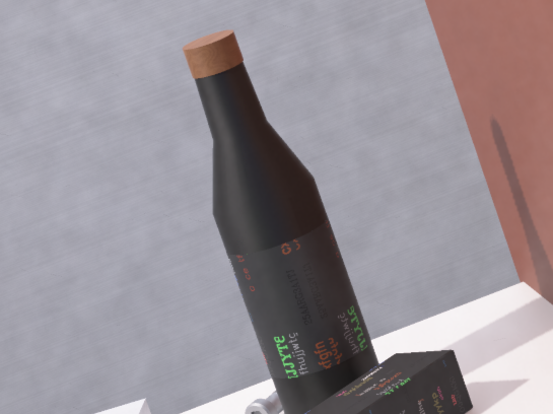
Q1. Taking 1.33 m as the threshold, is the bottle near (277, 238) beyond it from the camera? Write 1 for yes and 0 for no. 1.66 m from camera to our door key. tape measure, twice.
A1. 1

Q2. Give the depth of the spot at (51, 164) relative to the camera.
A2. I'd say 4.1 m.

